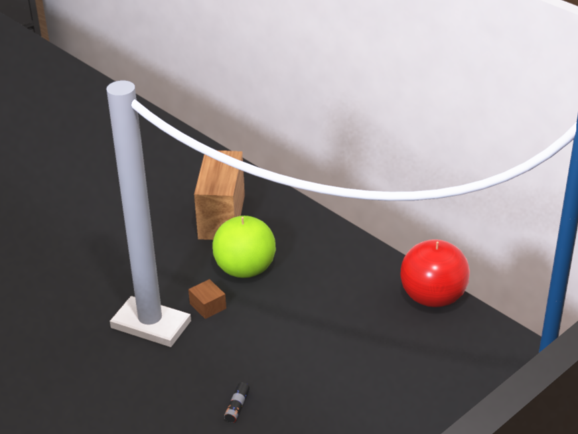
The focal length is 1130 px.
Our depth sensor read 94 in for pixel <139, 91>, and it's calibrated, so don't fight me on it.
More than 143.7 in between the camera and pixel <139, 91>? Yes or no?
no
